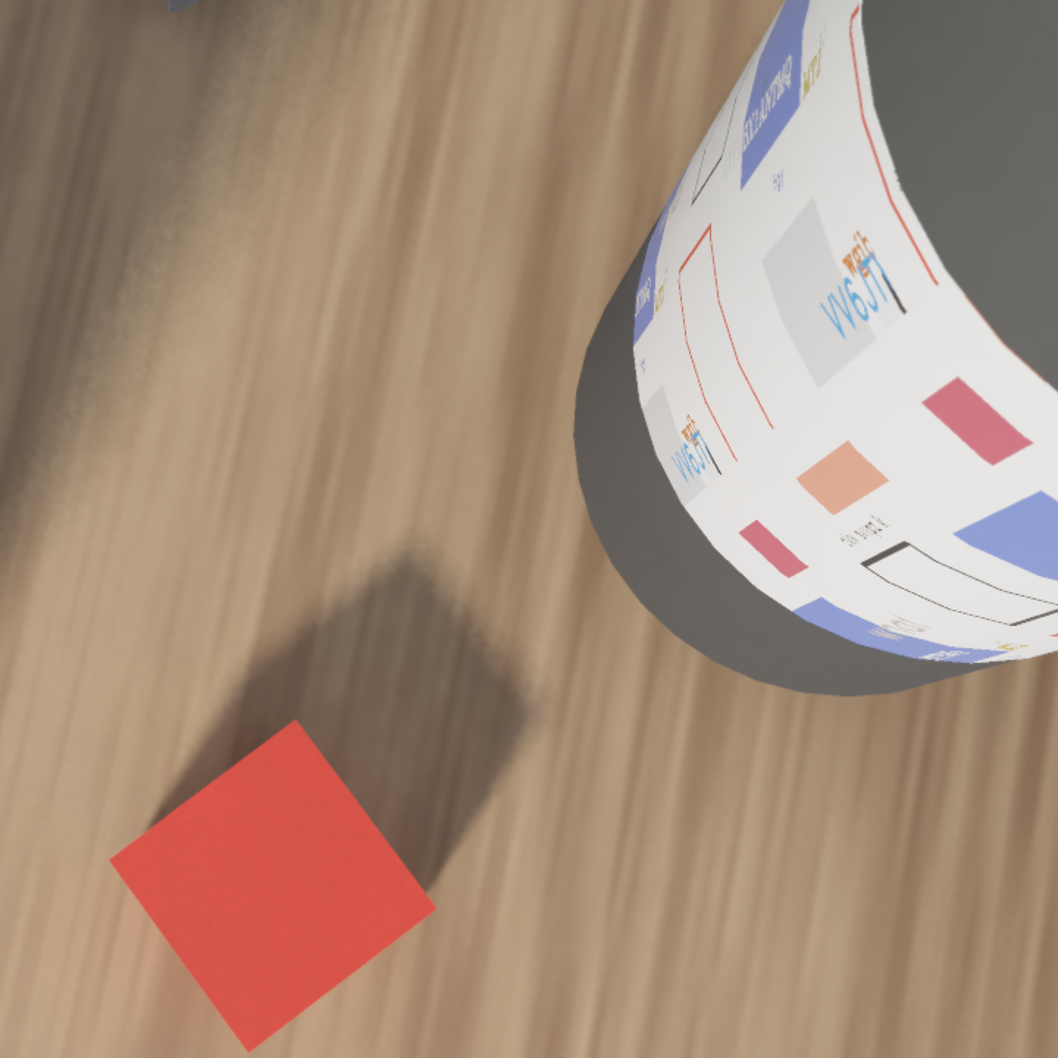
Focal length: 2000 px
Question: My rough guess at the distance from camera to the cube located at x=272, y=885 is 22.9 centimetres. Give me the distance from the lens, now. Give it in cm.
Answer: 19.9

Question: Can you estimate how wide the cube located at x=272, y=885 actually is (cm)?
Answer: 2.3

